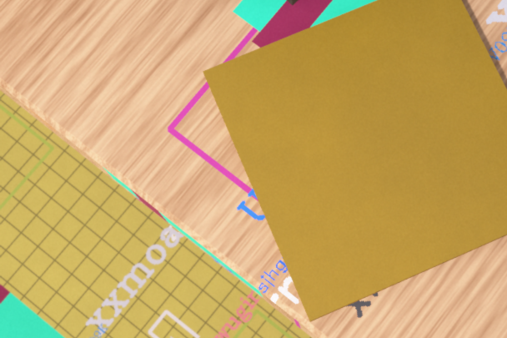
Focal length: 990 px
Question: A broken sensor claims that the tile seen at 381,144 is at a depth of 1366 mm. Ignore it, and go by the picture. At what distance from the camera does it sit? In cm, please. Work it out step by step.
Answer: Real size ≈ 9.1 cm
Edge pixels: (256, 196), (506, 88)
Size in pixels = √((506 − 256)² + (196 − 88)²) = 272 px
Depth = focal length × real size / size in pixels = 990 × 9.1 / 272 = 33.1 cm
